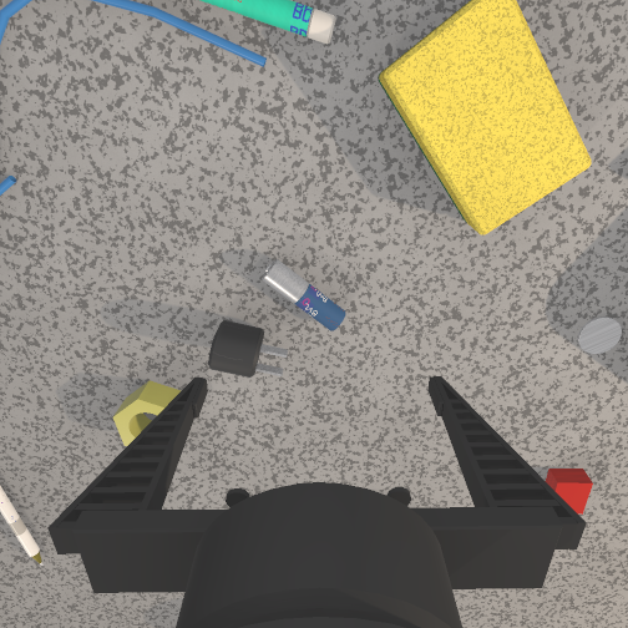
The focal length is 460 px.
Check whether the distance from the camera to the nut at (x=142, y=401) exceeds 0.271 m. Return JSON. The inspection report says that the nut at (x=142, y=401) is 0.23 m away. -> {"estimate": false}
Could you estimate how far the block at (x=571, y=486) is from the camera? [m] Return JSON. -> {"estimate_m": 0.255}
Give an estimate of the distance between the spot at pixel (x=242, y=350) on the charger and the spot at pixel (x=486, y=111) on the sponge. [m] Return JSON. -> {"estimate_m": 0.136}
